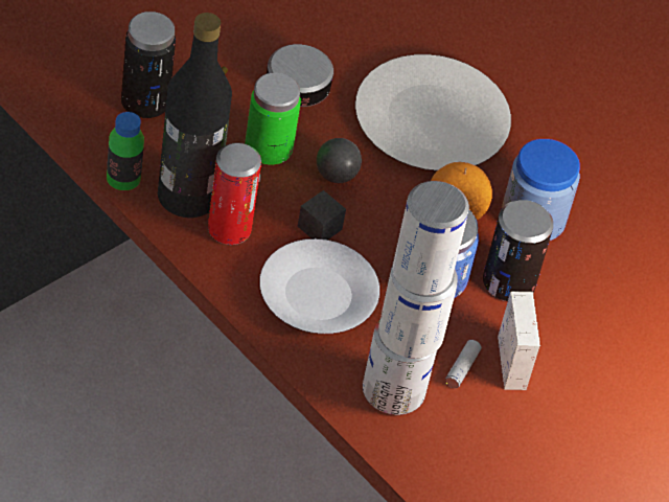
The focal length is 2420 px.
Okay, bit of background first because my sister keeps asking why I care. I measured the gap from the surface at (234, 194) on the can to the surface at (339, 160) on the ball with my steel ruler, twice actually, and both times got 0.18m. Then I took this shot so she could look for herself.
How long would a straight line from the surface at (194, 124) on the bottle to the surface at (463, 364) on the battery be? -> About 0.43m.
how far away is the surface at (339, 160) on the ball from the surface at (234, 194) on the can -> 0.18m.
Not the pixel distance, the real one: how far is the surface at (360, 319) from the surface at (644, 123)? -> About 0.54m.
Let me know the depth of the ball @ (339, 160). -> About 3.01m.
